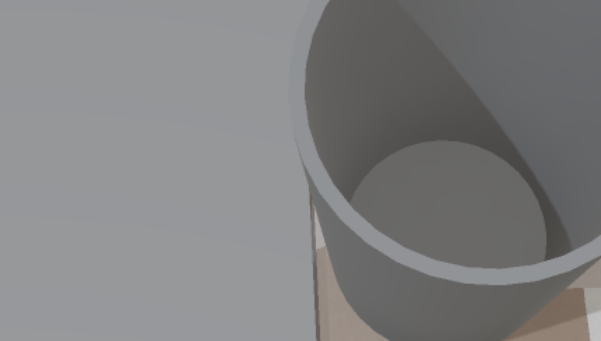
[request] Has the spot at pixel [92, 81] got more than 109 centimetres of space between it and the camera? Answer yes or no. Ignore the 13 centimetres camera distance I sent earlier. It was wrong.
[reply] Yes.
